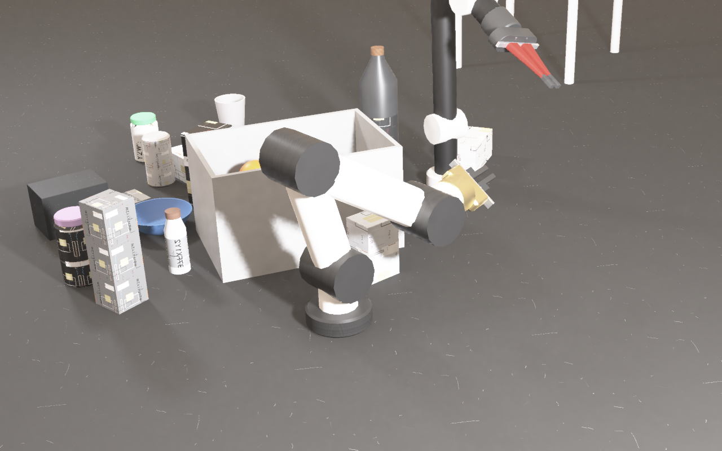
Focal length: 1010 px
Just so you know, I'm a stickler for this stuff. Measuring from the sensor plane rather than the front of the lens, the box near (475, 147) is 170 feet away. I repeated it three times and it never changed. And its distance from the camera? Roughly 7.8 feet. The 170 feet figure must have the wrong number or unit.
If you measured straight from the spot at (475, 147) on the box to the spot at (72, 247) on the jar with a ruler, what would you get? Roughly 3.1 feet in a straight line.
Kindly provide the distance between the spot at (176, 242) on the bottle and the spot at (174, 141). Roughly 2.6 feet.
